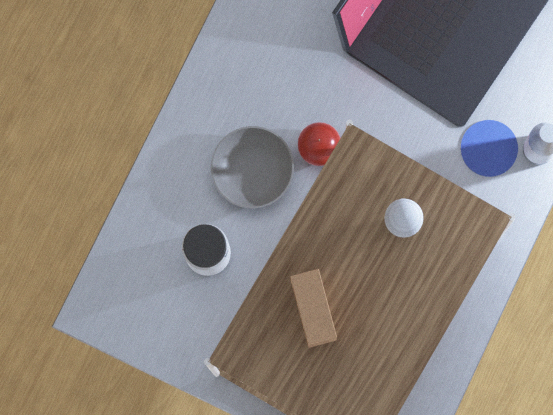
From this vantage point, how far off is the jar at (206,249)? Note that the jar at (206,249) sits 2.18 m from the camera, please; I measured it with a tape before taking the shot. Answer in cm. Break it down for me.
Depth ≈ 218.0 cm (given)
So the depth is 218.0 cm.
